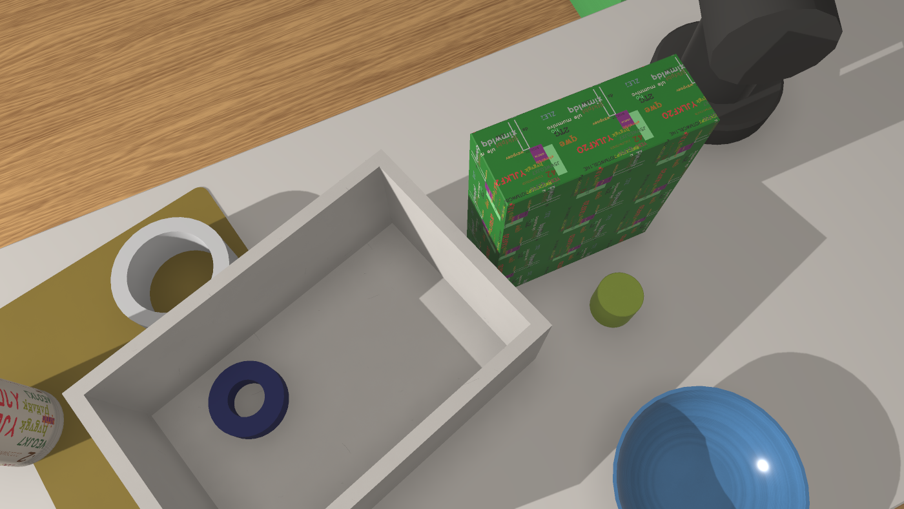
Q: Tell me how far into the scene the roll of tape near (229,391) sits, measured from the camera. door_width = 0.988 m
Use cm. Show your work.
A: Real size ≈ 6.9 cm
Endpoints: (213, 382), (283, 417)
Size in the image = √((283 − 213)² + (417 − 382)²) = 78 px
Focal length ≈ 680 px
Distance from the camera = focal length × real size ÷ size in the image = 680 × 6.9 ÷ 78 = 60.2 cm
